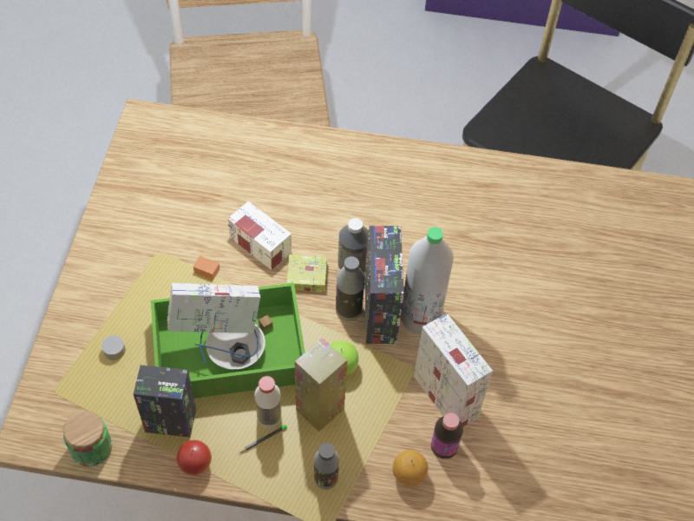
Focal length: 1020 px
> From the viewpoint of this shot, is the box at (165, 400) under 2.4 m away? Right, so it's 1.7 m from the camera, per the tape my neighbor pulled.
yes
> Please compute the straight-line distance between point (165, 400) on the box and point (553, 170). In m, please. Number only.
1
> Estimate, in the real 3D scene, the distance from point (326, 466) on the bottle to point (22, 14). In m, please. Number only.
2.2
